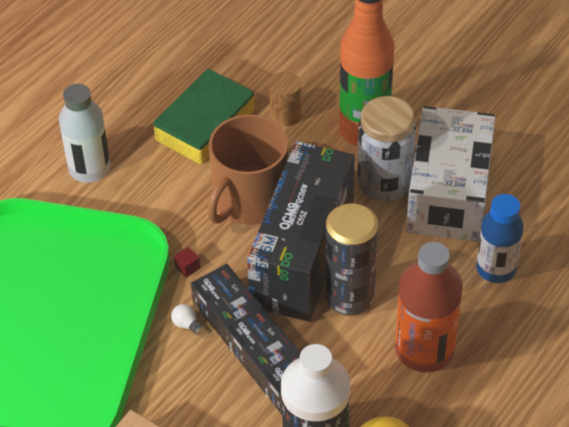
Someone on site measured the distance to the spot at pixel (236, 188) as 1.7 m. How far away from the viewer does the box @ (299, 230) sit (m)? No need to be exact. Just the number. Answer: 1.6
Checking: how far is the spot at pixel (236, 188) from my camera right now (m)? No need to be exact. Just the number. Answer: 1.7
